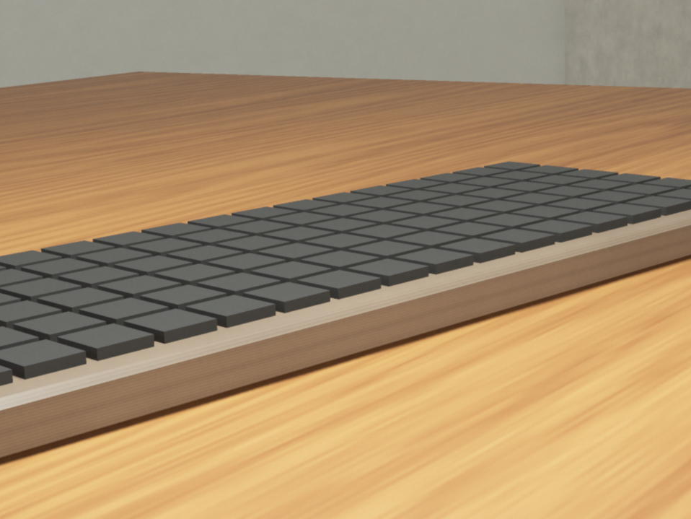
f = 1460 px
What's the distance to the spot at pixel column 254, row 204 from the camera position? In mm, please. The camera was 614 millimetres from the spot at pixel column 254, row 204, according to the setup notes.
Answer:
614 millimetres
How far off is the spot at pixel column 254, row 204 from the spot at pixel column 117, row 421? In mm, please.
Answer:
297 millimetres
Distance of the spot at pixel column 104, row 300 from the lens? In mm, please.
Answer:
375 millimetres
